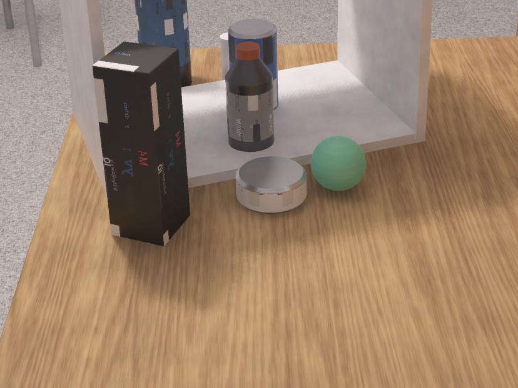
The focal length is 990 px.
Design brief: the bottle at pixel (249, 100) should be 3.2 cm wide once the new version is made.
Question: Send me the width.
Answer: Just about 5.9 cm.

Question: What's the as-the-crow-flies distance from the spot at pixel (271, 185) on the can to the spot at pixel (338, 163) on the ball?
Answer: It's about 8.4 cm.

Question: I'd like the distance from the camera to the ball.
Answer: It's 116.9 cm away.

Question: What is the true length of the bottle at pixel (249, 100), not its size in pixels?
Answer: I make the bottle at pixel (249, 100) about 14.2 cm.

